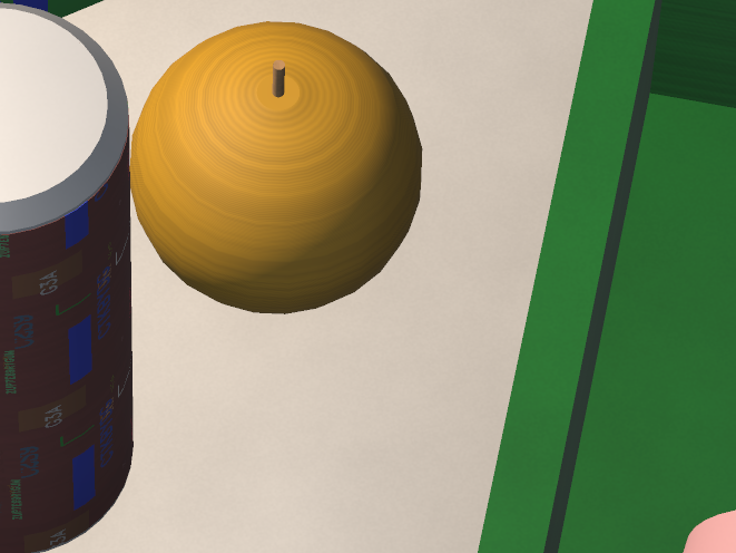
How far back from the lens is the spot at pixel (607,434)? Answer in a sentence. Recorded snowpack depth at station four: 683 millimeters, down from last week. The depth of the spot at pixel (607,434) is 1163 millimeters.
